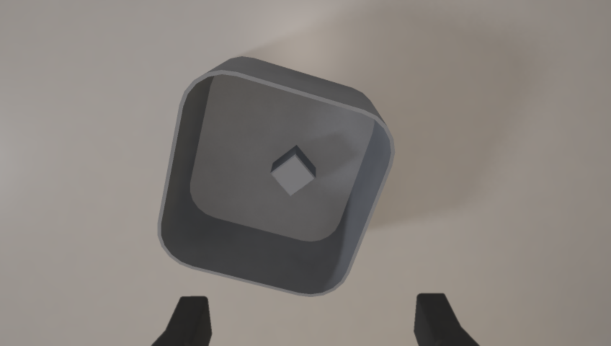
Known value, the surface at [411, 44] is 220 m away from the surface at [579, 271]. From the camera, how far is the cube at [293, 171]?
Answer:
264 millimetres
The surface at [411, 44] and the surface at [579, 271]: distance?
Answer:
220 m can't be right. It looks like about 219 millimetres.
